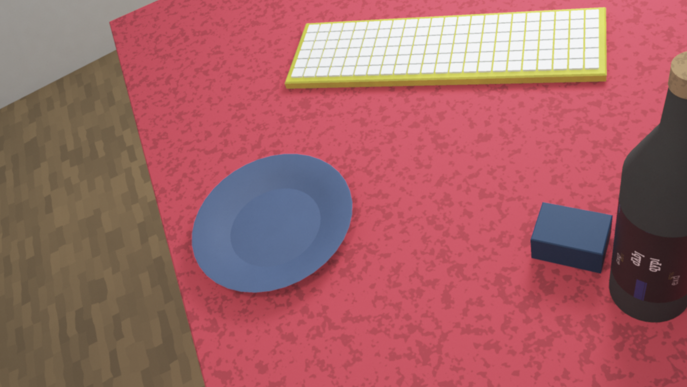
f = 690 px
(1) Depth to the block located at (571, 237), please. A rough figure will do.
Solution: Approx. 28 inches.
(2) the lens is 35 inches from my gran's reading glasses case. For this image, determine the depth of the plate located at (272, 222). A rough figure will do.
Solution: Approx. 34 inches.
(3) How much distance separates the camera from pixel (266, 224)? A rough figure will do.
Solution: Approx. 34 inches.
